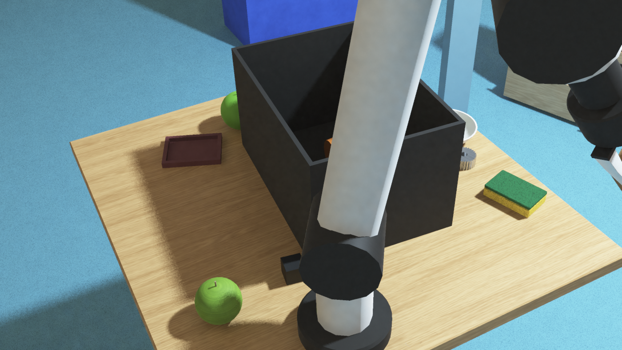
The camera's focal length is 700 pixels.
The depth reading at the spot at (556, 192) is 243 cm.
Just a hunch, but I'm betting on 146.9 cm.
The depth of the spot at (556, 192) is 243 cm.
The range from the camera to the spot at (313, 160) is 136.4 cm.
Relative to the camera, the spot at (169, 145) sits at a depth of 141.5 cm.
